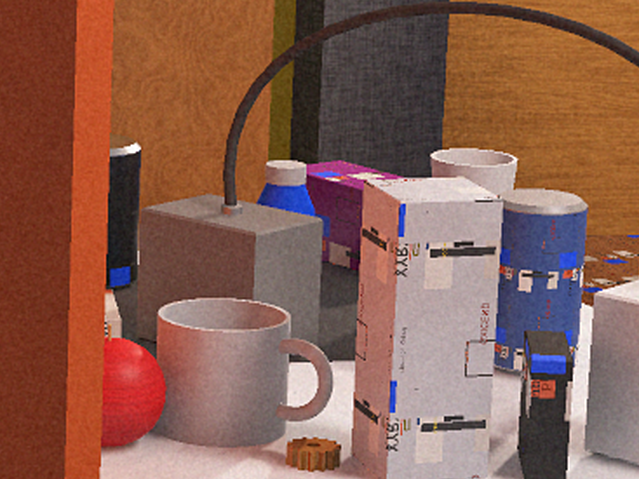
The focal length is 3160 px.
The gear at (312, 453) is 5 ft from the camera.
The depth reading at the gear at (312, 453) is 5 ft.
